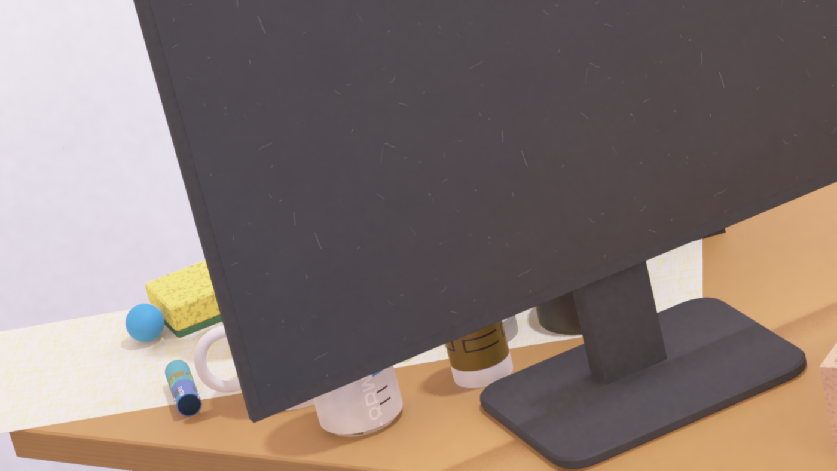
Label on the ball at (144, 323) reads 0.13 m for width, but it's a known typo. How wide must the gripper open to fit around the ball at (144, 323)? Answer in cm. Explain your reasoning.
Distance from the camera ≈ 275.8 cm
Edges: (131, 309), (158, 336)
Apparent size = √((158 − 131)² + (336 − 309)²) = 38 px
Focal length ≈ 3230 px
Real size = distance from the camera × apparent size / focal length = 275.8 × 38 / 3230 = 3.2 cm
